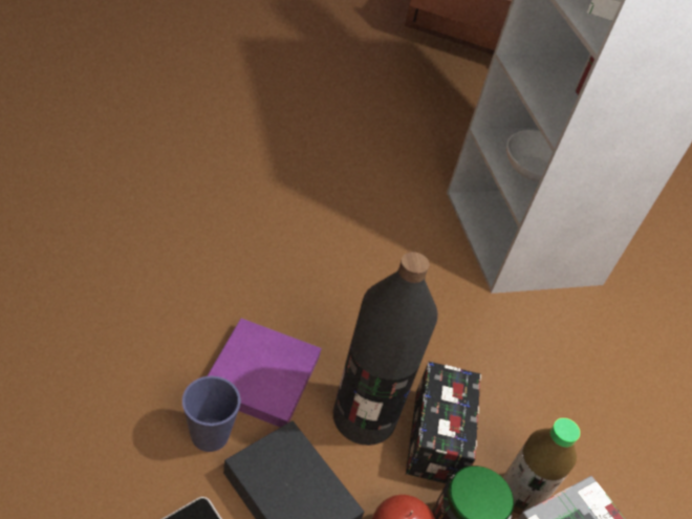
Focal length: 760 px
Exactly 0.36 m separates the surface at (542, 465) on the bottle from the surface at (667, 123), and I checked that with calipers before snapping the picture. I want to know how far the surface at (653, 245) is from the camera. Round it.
~1.02 m
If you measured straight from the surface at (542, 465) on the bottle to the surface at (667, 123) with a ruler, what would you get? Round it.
0.36 m
